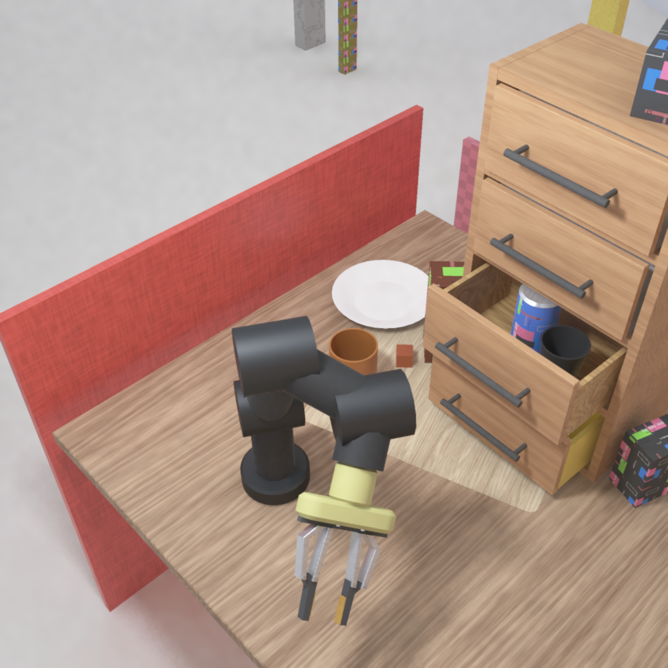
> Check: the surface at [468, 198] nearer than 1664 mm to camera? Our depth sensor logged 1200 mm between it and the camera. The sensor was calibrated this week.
yes
